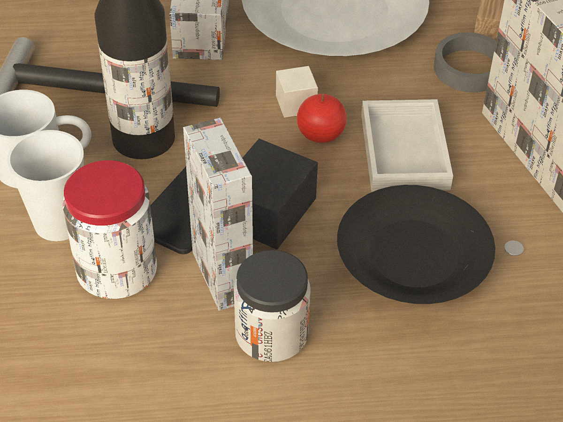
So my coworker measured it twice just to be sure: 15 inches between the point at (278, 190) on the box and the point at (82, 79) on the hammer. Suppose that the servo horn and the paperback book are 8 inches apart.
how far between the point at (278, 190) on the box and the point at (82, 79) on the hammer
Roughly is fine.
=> 15 inches
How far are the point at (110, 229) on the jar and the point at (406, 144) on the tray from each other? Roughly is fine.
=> around 19 inches
